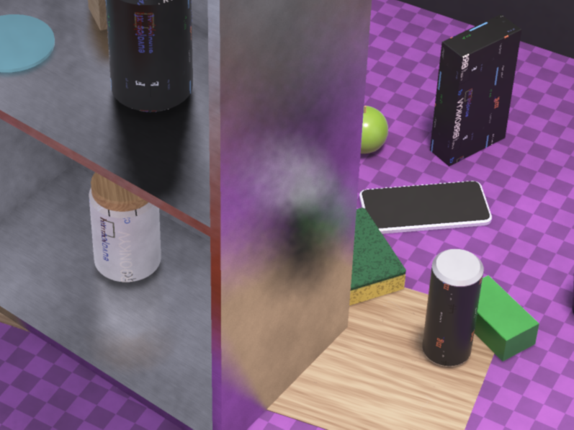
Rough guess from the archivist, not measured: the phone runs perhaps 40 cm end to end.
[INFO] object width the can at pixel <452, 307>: 5 cm
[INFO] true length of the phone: 14 cm
